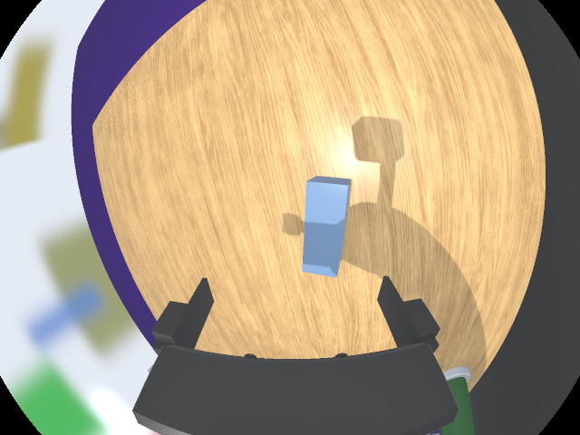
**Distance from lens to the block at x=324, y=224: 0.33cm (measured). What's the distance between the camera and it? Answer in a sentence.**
I think there's been a mix-up: it looks like 20.2cm, not 0.33cm.

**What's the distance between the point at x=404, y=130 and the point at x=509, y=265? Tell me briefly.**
About 25.6cm.

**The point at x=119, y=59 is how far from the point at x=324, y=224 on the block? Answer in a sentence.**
My estimate is 277.9cm.

